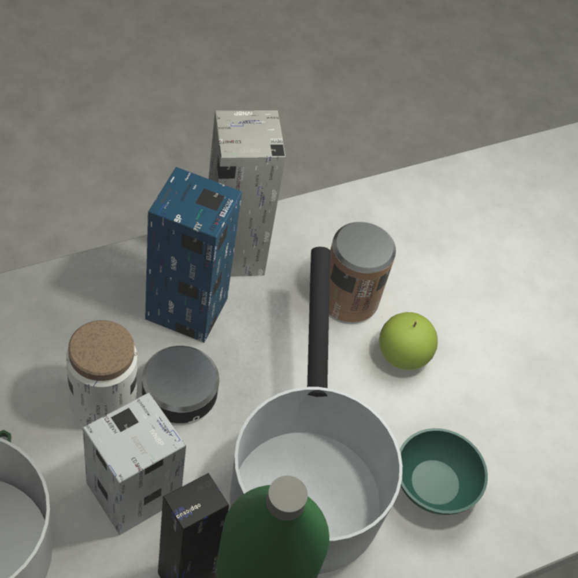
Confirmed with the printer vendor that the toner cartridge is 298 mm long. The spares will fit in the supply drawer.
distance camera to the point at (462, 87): 2507 mm
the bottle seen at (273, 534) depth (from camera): 827 mm
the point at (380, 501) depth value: 1151 mm
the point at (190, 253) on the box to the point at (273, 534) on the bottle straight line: 384 mm
